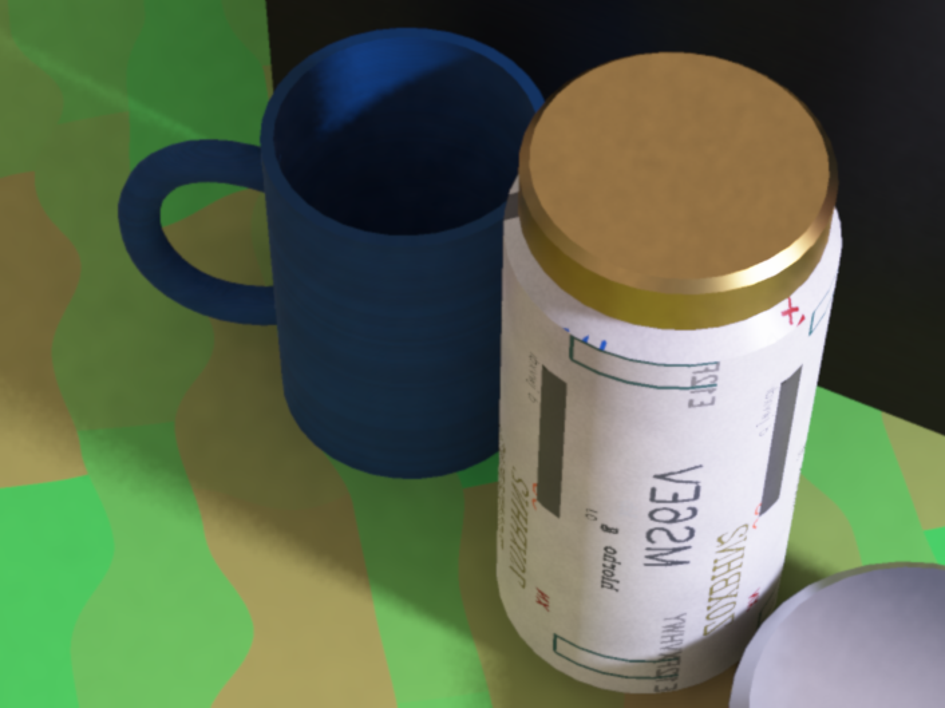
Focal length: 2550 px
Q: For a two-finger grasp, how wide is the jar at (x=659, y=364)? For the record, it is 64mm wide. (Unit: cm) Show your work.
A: Physical size ≈ 6.4 cm (your figure)
So the width is 6.4 cm.
